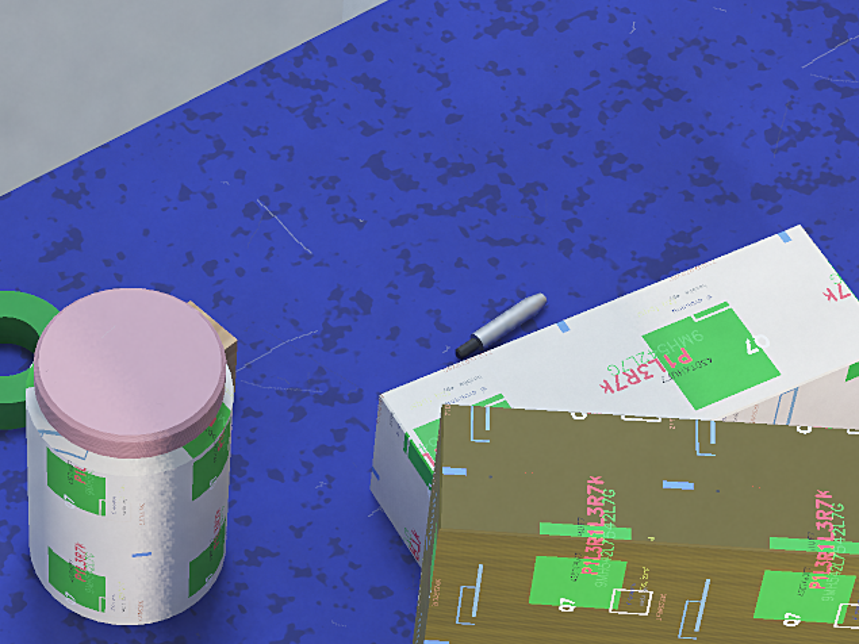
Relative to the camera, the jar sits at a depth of 150 centimetres.
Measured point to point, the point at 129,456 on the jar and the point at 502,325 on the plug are 25 centimetres apart.
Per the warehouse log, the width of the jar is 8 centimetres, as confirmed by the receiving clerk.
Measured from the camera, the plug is 168 centimetres away.
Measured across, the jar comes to 8 centimetres.
